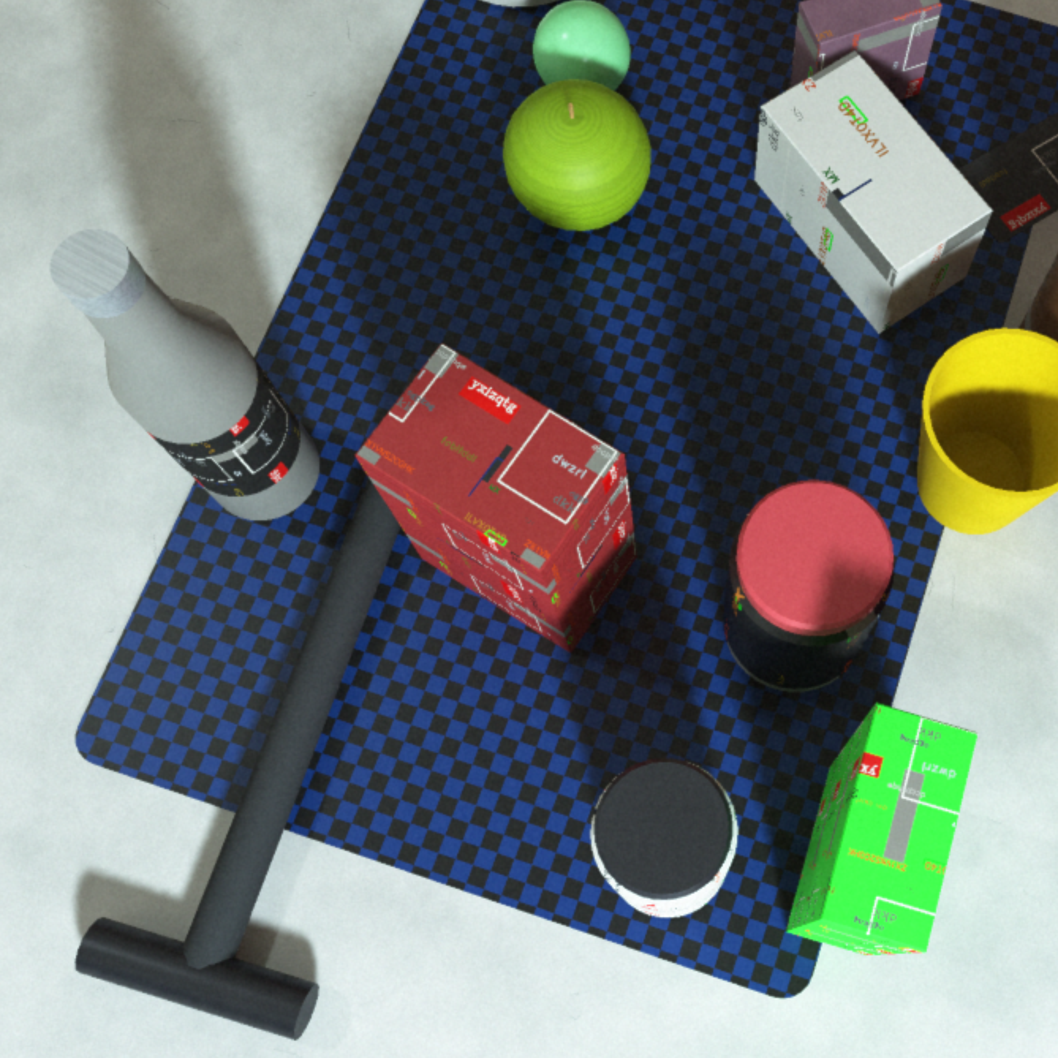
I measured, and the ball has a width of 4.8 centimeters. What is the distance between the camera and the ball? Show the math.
Actual span ≈ 4.8 cm (from the question)
Edge pixels: (535, 40), (628, 47)
Span in the image = √((628 − 535)² + (47 − 40)²) = 93 px
Focal length ≈ 1380 px
Distance from the camera = focal length × actual span / span in the image = 1380 × 4.8 / 93 = 71.2 cm
